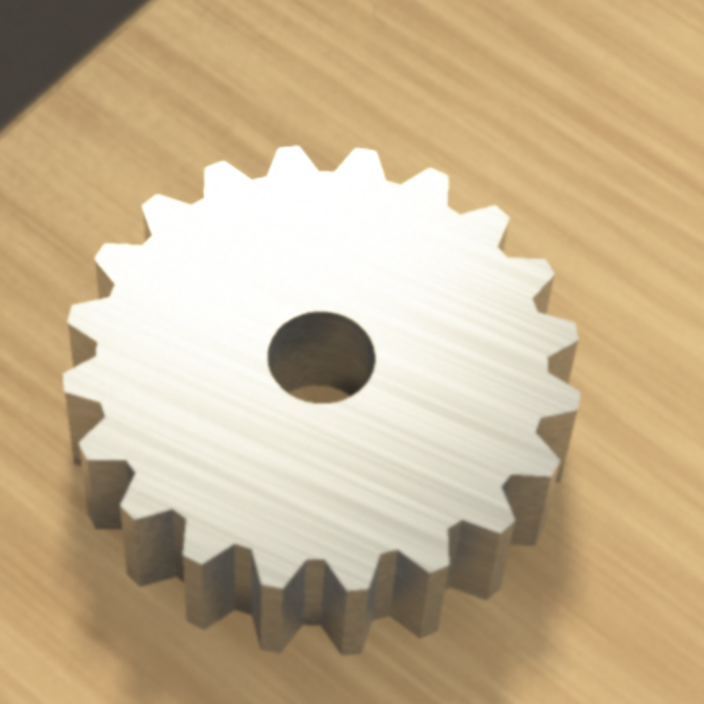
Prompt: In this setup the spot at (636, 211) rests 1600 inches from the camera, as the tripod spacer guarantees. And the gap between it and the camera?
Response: About 11.3 inches, going by the photo. Is 1600 inches a typo?

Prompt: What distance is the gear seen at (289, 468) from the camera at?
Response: approx. 9.8 inches

